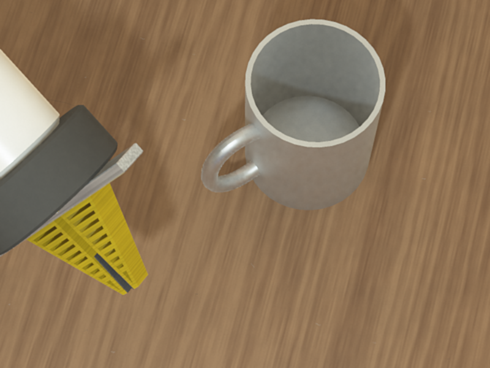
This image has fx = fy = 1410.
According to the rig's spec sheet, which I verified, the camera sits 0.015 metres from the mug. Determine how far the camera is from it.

About 0.892 metres, going by the photo. Is 0.015 metres a typo?

